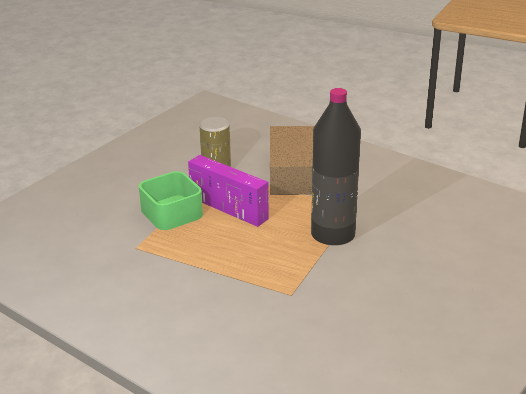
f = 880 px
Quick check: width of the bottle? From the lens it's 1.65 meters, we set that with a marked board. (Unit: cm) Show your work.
Depth = 165.0 cm (your figure)
Opposite edges: (312, 165), (358, 167)
Size in pixels = sqrt((358 - 312)^2 + (167 - 165)^2) = 46 px
Actual size = depth * size in pixels / focal length = 165.0 * 46 / 880 = 8.6 cm
